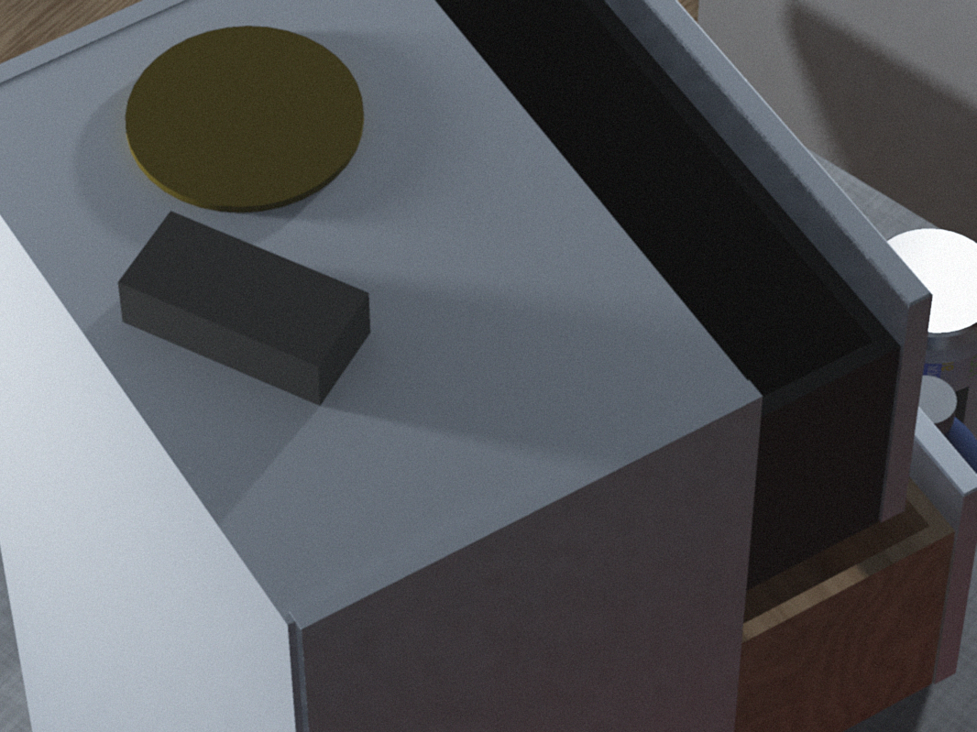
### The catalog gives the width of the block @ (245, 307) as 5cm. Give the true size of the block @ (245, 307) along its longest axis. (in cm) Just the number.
10

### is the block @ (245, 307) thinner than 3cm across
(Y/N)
N

